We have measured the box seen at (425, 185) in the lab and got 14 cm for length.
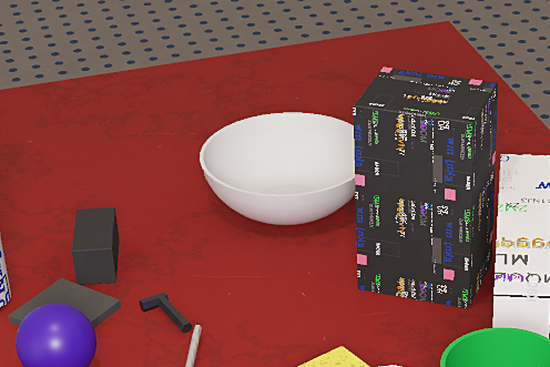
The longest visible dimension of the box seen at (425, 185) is 14 cm.
